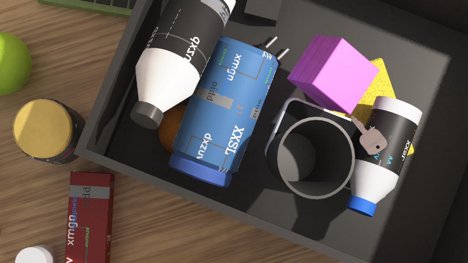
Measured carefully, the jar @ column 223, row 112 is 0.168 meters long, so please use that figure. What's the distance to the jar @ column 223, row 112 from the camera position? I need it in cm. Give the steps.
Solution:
True size ≈ 16.8 cm (as stated)
Endpoints: (196, 178), (248, 44)
Apparent size = √((248 − 196)² + (178 − 44)²) = 144 px
Focal length ≈ 1000 px
Depth = focal length × true size ÷ apparent size = 1000 × 16.8 ÷ 144 = 116.7 cm
